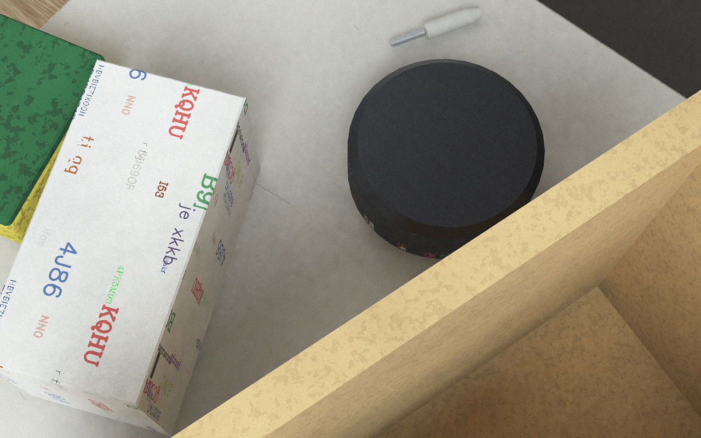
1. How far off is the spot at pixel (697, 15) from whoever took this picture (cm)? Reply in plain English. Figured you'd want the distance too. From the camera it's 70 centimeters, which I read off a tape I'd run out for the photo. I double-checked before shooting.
In camera coordinates, the spot at pixel (697, 15) has a depth of 70 centimeters.
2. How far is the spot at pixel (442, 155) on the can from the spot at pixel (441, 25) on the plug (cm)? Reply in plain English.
From the spot at pixel (442, 155) on the can to the spot at pixel (441, 25) on the plug it is 7.8 centimeters.
